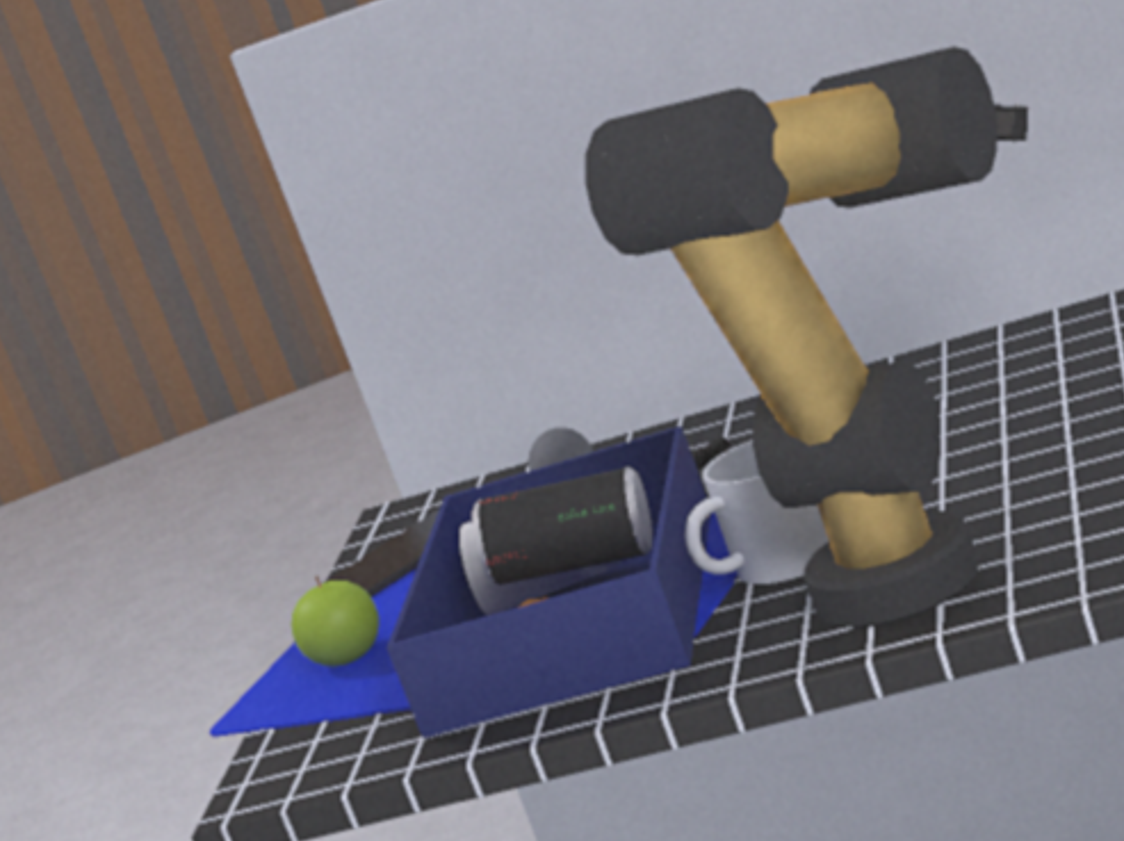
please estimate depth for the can 2.01 metres.
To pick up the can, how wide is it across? 0.06 metres.
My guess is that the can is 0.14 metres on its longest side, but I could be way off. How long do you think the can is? 0.13 metres.
